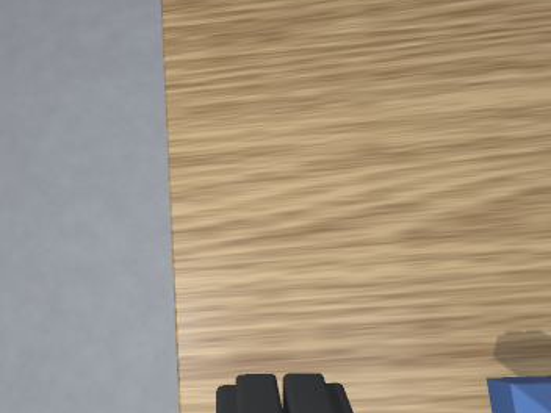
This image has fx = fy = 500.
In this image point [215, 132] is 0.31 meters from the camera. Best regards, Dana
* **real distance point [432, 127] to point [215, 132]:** 0.132 meters
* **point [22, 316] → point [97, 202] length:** 0.276 meters
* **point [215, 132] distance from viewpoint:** 0.31 meters
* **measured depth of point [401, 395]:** 0.273 meters
